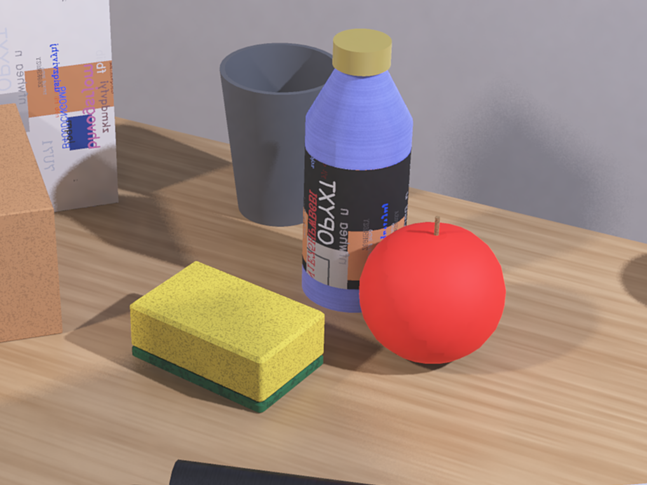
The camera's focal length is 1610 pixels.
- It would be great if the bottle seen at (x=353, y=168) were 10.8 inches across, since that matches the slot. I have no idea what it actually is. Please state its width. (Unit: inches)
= 2.2
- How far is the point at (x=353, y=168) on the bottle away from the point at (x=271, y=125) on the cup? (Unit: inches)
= 3.8
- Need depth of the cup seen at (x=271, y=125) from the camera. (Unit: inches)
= 35.8
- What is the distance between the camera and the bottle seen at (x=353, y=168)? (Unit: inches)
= 32.6
